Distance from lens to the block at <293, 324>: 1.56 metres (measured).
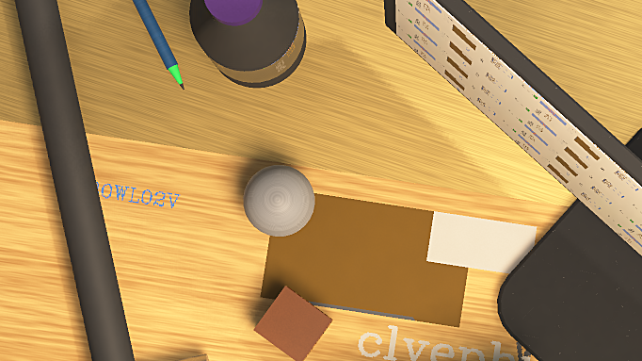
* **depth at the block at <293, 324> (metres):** 1.56
